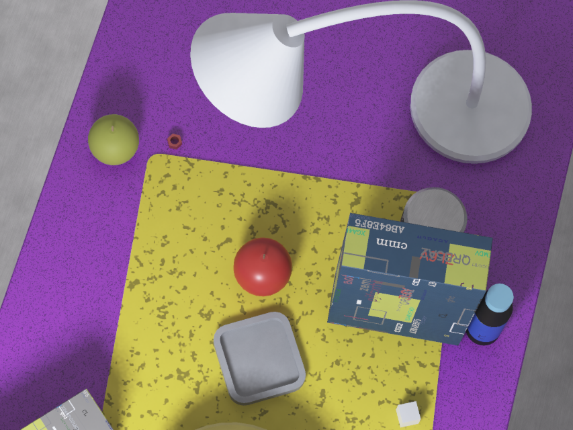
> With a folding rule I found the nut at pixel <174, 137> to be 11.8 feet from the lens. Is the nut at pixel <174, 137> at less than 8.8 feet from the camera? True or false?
false
